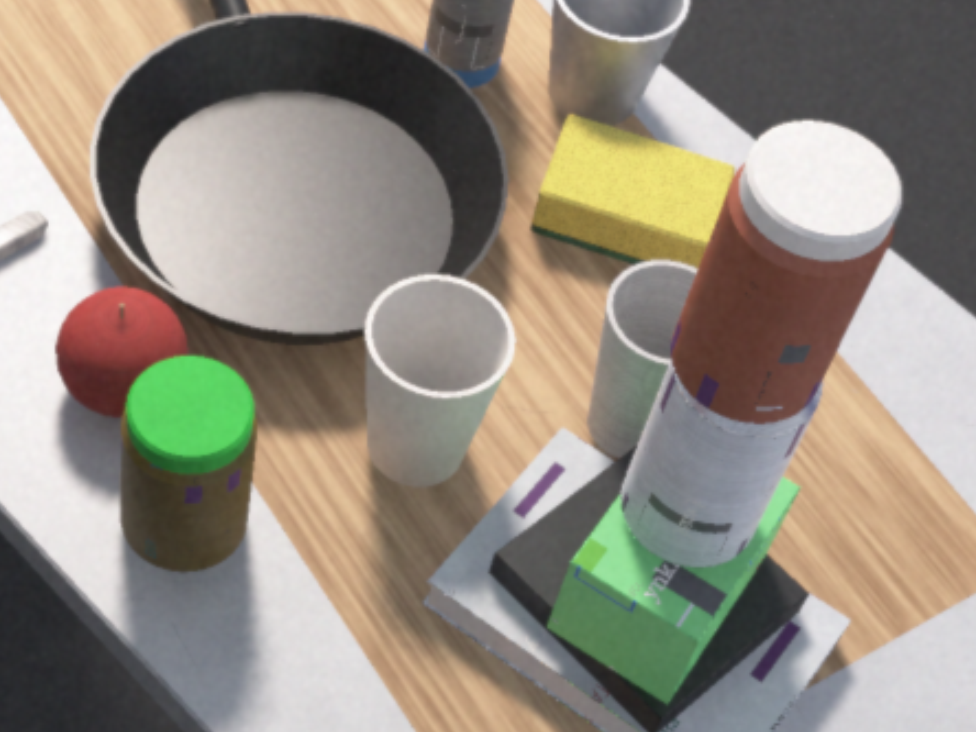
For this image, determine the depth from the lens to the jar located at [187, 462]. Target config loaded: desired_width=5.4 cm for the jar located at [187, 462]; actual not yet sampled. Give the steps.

Real size ≈ 6.4 cm
Opposite edges: (122, 463), (253, 463)
Apparent size = 253 - 122 = 131 px
Focal length ≈ 2060 px
Depth = focal length × real size / apparent size = 2060 × 6.4 / 131 = 100.6 cm
